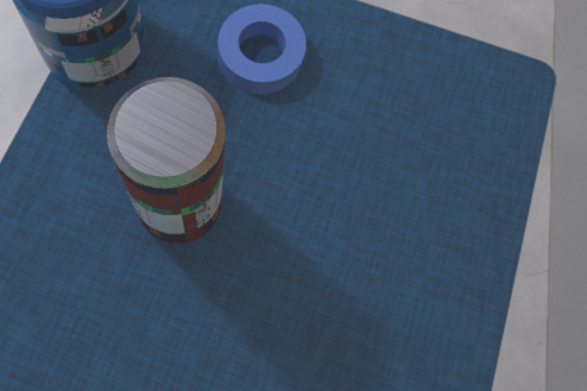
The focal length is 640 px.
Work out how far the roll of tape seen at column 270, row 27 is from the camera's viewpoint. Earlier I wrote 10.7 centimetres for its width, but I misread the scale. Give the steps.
True span ≈ 5.8 cm
Opposite edges: (218, 49), (304, 49)
Apparent span = 304 − 218 = 86 px
Depth = focal length × true span / apparent span = 640 × 5.8 / 86 = 43.2 cm
